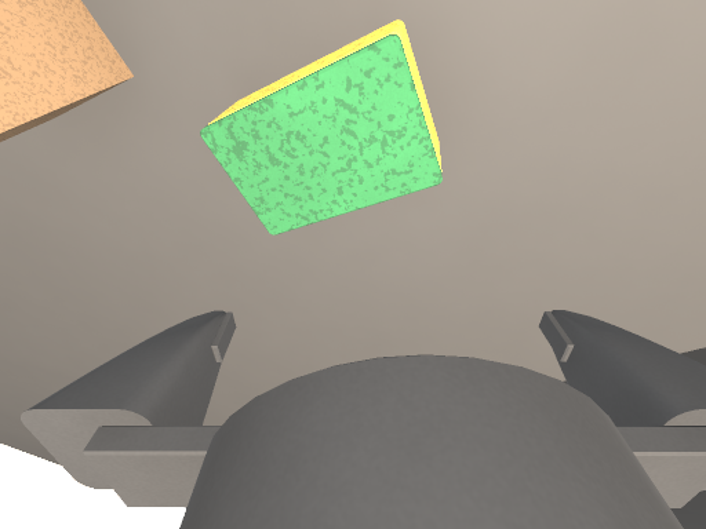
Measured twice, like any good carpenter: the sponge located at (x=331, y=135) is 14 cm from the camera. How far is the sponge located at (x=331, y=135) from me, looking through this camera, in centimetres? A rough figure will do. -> 14 cm
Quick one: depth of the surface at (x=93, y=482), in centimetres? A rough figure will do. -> Roughly 9 cm
